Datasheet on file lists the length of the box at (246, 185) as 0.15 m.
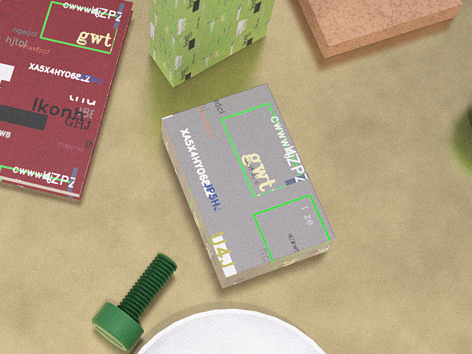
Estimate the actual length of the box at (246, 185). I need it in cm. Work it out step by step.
Actual size ≈ 15.0 cm (from the question)
Answer: 15.0 cm
